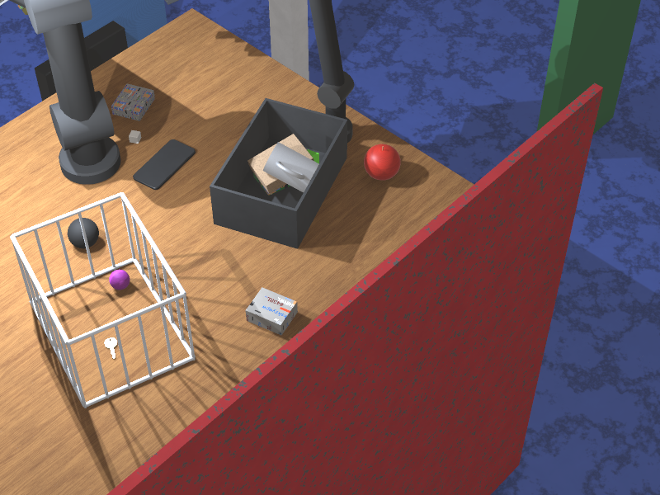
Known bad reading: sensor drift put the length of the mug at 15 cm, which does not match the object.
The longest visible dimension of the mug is 10 cm.
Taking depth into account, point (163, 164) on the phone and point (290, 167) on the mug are 34 cm apart.
